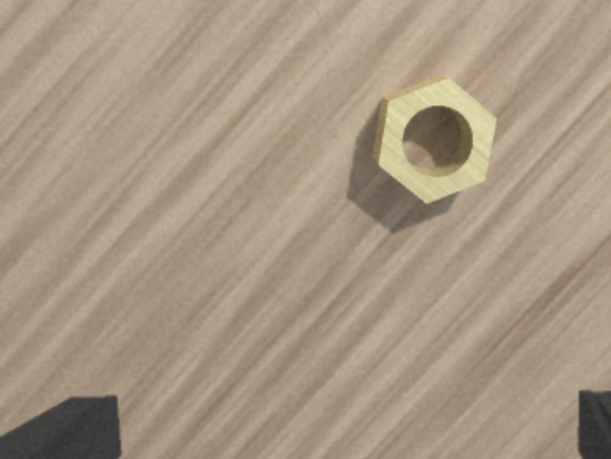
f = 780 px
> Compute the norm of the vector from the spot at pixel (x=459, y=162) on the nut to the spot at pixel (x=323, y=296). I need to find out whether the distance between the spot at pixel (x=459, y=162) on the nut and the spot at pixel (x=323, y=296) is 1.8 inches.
1.9 inches.
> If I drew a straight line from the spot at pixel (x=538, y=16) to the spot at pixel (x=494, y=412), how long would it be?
4.1 inches.
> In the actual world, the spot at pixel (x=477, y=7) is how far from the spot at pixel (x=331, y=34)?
1.4 inches.
